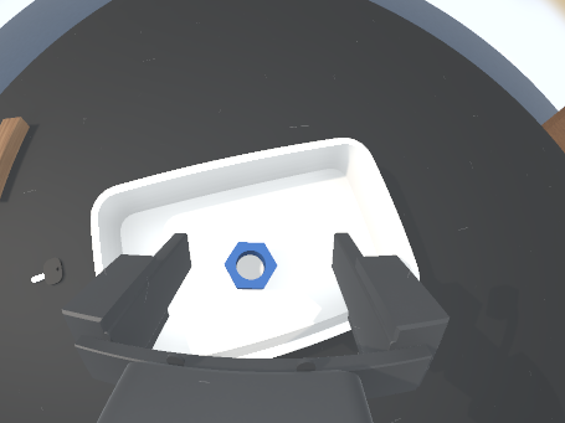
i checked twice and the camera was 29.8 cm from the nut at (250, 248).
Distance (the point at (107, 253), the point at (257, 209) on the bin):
19.1 cm
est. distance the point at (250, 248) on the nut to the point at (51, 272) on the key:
28.3 cm
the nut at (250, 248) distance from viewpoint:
29.8 cm
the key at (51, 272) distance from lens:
26.9 cm
